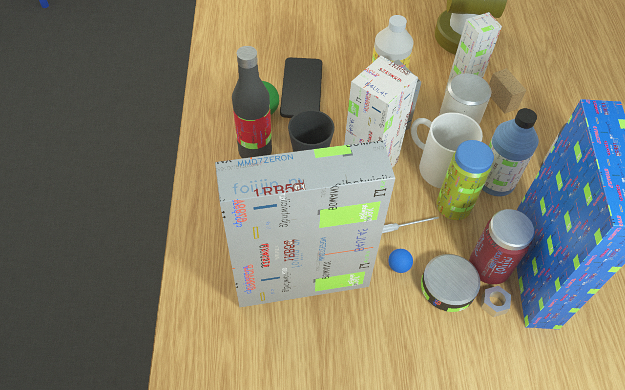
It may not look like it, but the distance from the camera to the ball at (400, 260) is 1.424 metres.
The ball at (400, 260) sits 1.424 metres from the camera.
